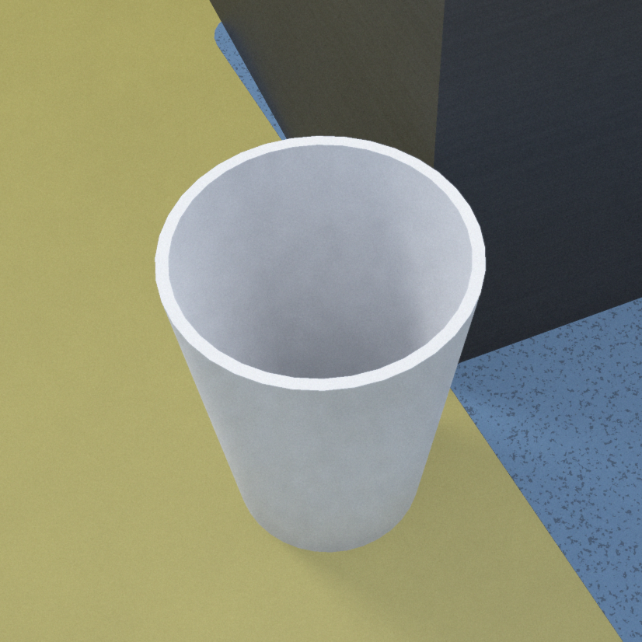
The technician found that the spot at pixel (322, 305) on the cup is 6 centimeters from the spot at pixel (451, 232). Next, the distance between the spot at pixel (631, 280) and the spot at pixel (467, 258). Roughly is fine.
12 centimeters
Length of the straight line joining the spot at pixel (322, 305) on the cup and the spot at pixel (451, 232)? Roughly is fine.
6 centimeters
